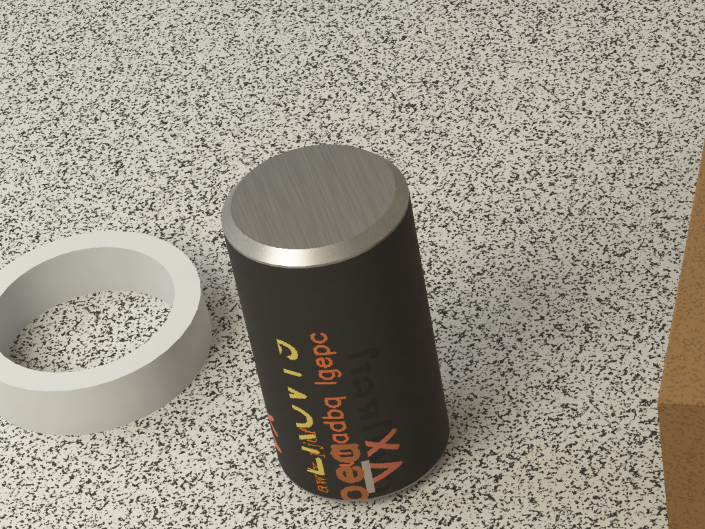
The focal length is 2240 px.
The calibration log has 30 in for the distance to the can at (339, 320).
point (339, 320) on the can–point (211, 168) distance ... 9.7 in.
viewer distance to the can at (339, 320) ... 30 in.
